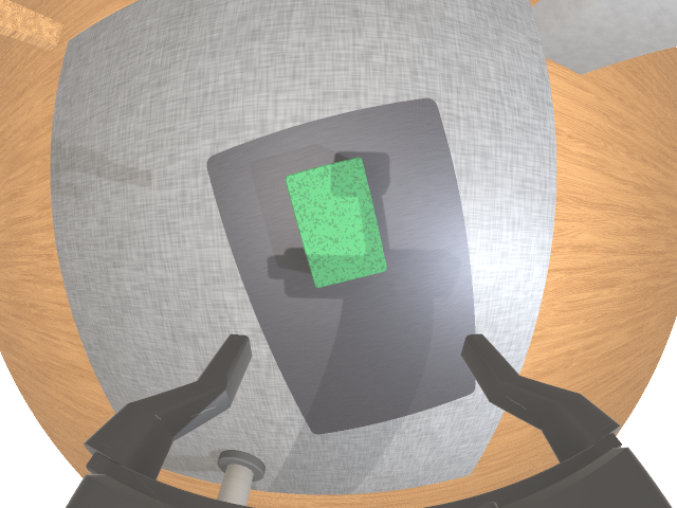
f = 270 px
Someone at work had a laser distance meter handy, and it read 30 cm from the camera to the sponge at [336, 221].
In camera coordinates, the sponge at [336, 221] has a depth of 30 cm.
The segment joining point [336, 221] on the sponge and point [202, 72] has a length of 30 cm.
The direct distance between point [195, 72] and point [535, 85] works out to 54 cm.
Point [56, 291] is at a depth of 137 cm.
